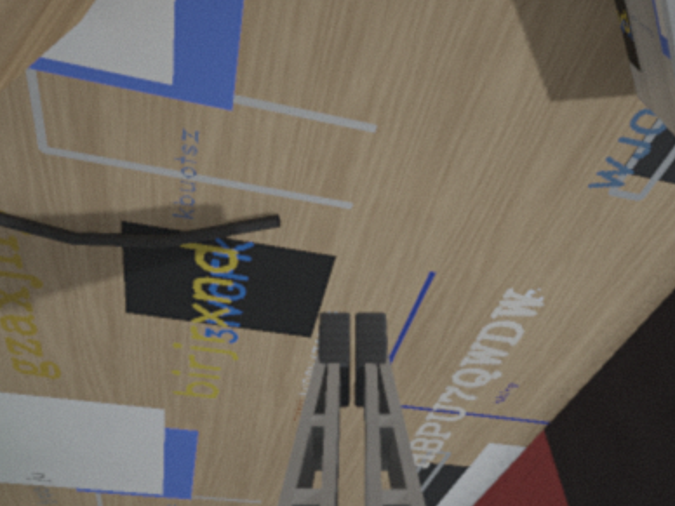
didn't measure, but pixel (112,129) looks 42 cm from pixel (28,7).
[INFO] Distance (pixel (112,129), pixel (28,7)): 8 cm
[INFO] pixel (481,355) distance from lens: 22 cm
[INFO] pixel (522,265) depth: 18 cm
